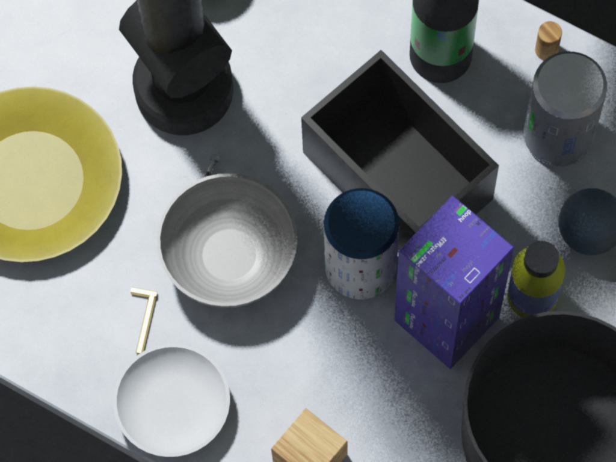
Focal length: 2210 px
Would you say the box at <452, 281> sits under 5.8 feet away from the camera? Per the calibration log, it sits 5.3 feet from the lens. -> Yes.
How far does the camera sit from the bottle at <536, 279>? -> About 5.6 feet.
